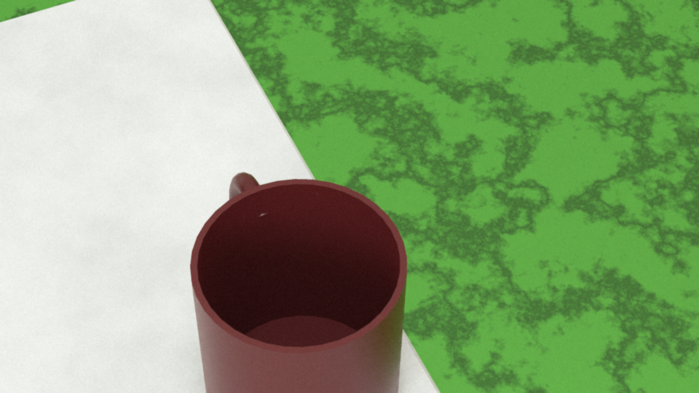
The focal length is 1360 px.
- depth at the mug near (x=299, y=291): 26.2 inches
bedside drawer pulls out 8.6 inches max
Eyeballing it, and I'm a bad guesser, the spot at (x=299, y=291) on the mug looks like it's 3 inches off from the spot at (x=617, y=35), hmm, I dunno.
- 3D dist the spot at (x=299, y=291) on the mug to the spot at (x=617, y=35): 50 inches
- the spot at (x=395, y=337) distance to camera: 23 inches
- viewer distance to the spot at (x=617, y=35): 72.7 inches
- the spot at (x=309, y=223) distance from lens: 24.6 inches
